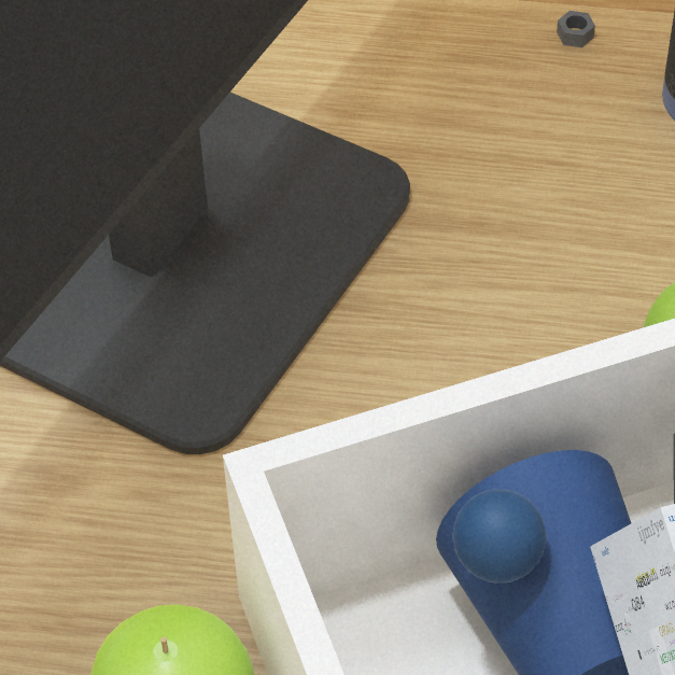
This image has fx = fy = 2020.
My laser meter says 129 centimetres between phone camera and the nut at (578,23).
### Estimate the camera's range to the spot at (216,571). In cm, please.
106 centimetres

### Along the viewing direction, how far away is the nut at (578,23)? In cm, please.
129 centimetres

